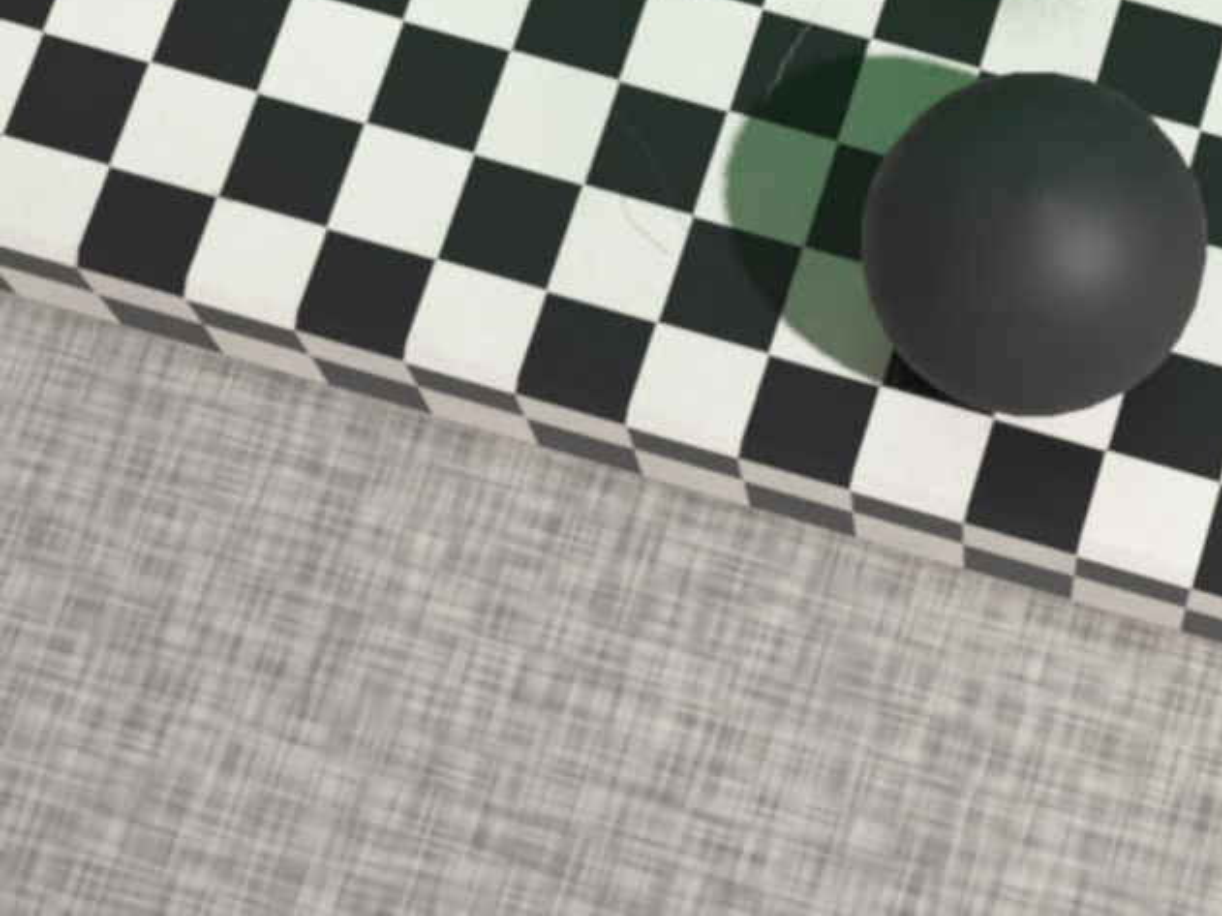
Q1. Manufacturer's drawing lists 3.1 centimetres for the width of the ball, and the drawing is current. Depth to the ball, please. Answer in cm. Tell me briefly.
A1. Seen from the camera, the ball lies at a depth of 32.3 centimetres.

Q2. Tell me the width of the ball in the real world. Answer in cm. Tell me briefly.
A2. The physical width of the ball comes out to 3.1 centimetres.

